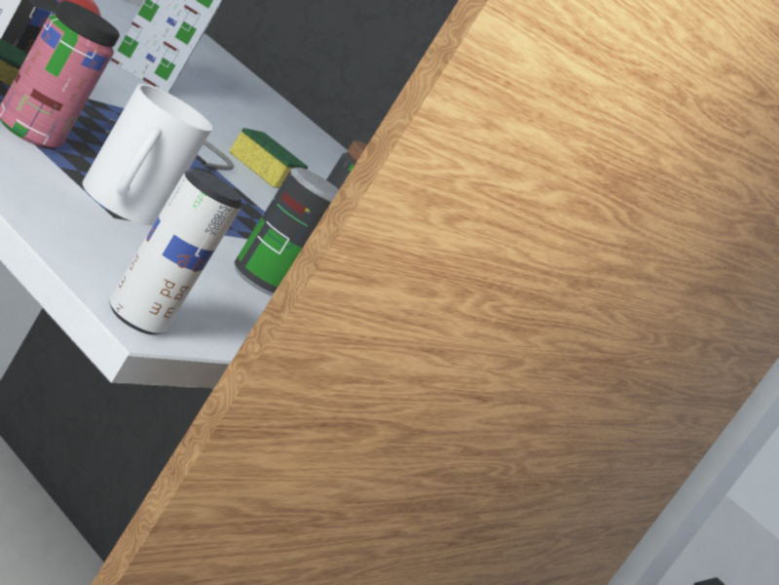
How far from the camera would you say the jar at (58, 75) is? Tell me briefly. Depth: 131.8 cm.
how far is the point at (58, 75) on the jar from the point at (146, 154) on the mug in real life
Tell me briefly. Close to 14.2 cm.
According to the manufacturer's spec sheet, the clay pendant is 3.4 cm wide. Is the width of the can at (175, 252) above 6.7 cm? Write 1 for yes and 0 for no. 0
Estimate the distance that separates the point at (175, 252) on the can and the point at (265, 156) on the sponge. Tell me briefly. Roughly 71.8 cm.
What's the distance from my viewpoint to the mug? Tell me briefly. Its depth is about 125.8 cm.
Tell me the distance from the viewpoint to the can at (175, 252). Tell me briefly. I'd estimate 106.2 cm.
